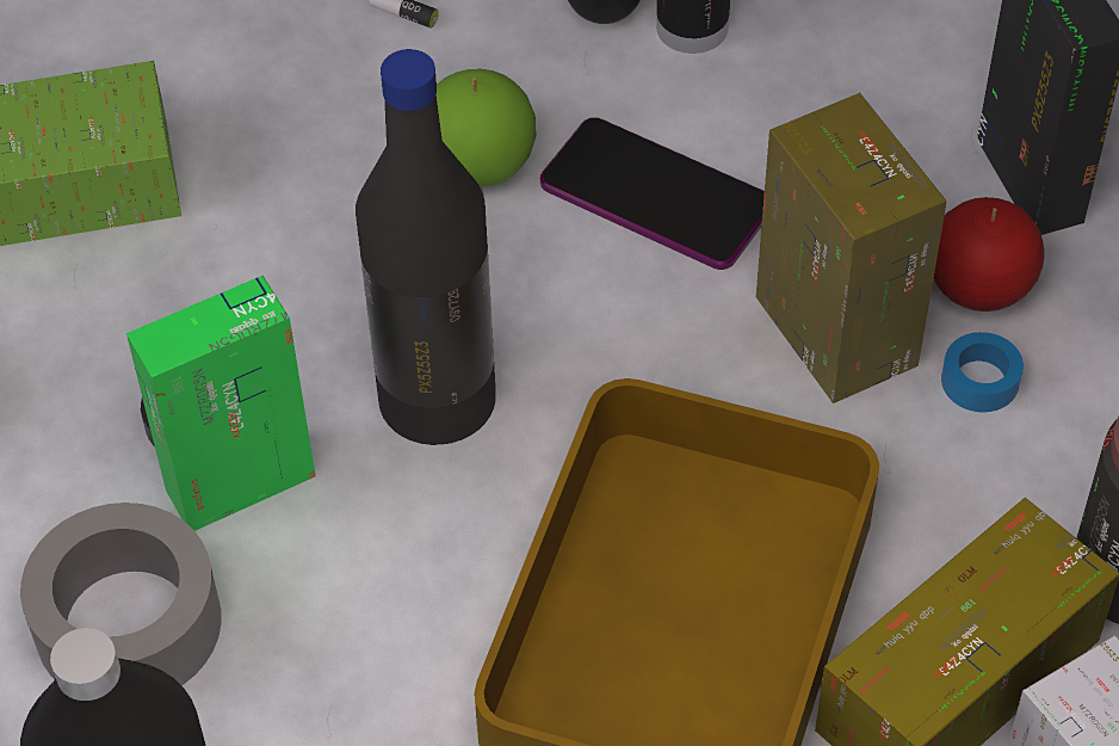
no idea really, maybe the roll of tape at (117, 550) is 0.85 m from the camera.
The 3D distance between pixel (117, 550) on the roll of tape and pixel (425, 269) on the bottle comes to 0.26 m.
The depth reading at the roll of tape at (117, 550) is 1.55 m.
